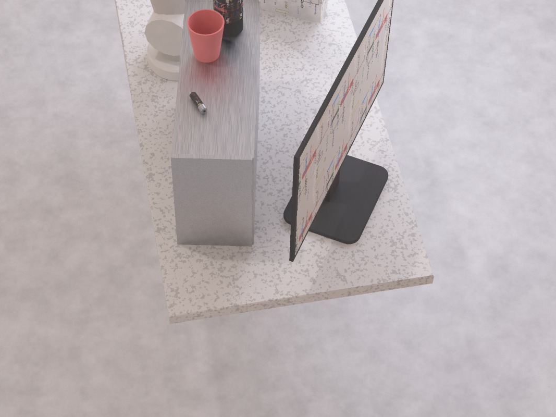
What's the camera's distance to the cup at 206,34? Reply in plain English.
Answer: The range from the camera to the cup at 206,34 is 2.6 metres.
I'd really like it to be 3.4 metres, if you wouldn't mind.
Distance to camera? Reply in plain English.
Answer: The camera is separated from the cup at 206,34 by 2.6 metres.
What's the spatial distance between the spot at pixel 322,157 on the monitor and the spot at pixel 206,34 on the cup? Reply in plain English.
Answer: The 3D distance between the spot at pixel 322,157 on the monitor and the spot at pixel 206,34 on the cup comes to 0.37 metres.
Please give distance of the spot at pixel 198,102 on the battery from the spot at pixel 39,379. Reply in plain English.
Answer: From the spot at pixel 198,102 on the battery to the spot at pixel 39,379 it is 1.01 metres.
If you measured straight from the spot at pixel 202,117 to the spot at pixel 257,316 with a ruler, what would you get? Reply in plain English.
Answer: Measured in 3D, the distance from the spot at pixel 202,117 to the spot at pixel 257,316 is 0.92 metres.
